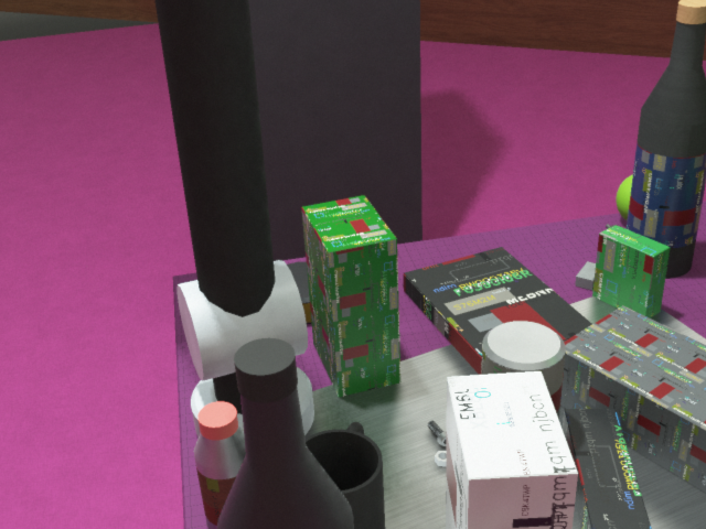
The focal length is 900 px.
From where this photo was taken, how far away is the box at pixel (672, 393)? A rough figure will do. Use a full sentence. The distance between the lens and the box at pixel (672, 393) is 0.77 metres.
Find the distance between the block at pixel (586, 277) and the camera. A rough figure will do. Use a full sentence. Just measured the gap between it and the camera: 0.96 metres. The distance from the camera to the block at pixel (586, 277) is 0.96 metres.
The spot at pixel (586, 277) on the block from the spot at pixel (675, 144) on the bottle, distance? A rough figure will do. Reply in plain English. Straight-line distance, the spot at pixel (586, 277) on the block to the spot at pixel (675, 144) on the bottle: 0.16 metres.
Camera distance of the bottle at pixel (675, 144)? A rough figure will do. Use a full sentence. Seen from the camera, the bottle at pixel (675, 144) lies at a depth of 0.9 metres.
